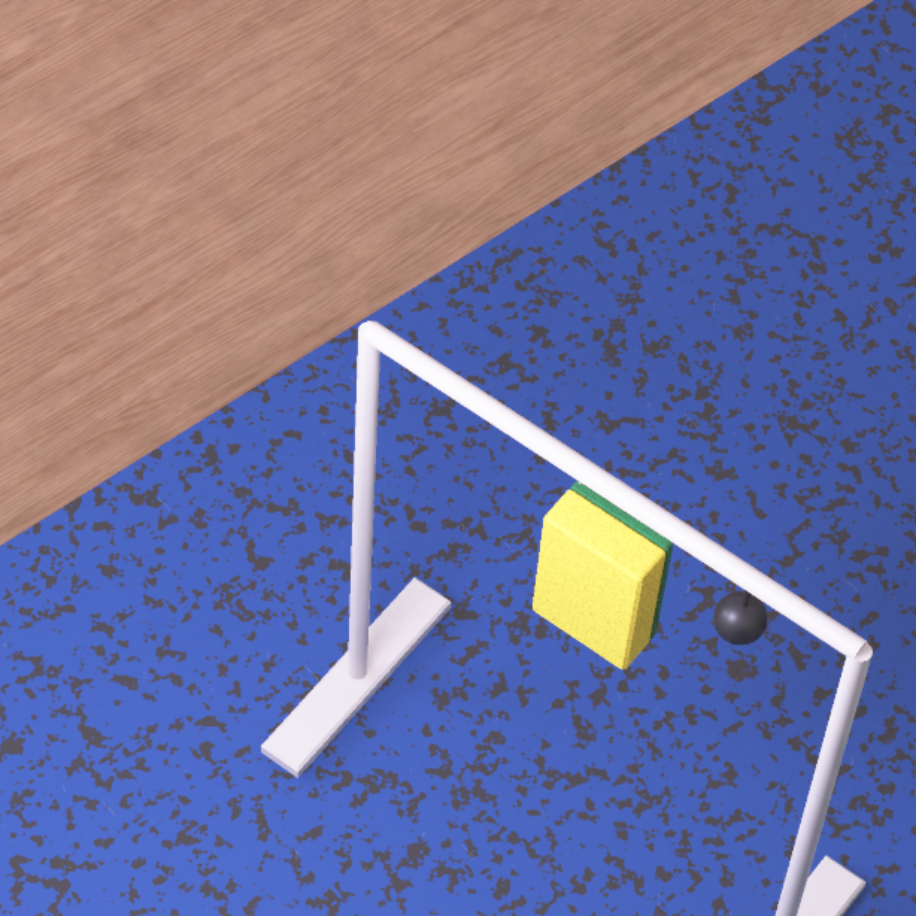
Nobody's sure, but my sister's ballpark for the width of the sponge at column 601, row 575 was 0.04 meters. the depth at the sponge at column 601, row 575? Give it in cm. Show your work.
Physical size ≈ 8.0 cm
Opposite edges: (541, 535), (658, 613)
Size in pixels = sqrt((658 - 541)^2 + (613 - 535)^2) = 141 px
Focal length ≈ 3520 px
Distance from the camera = focal length * physical size / size in pixels = 3520 * 8.0 / 141 = 199.7 cm
